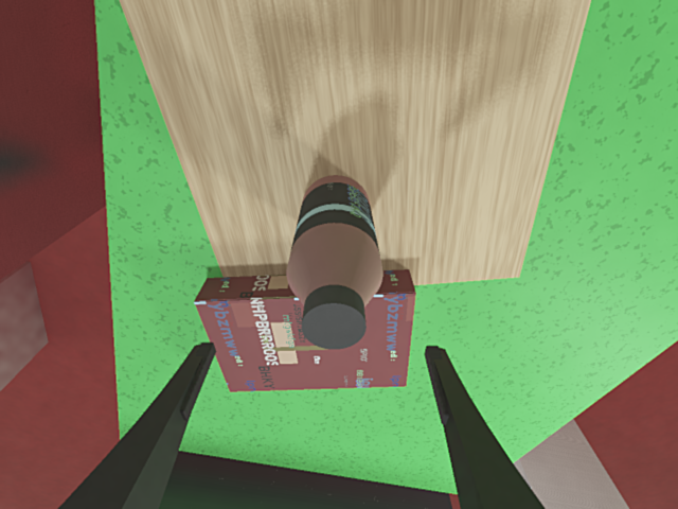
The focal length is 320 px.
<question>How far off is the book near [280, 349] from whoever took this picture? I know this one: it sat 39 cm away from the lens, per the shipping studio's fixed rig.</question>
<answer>39 cm</answer>
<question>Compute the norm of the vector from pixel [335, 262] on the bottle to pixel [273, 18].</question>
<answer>Approximately 19.5 cm</answer>
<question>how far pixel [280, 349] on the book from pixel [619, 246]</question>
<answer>Approximately 40.4 cm</answer>
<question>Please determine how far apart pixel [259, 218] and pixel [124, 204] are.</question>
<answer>Approximately 13.7 cm</answer>
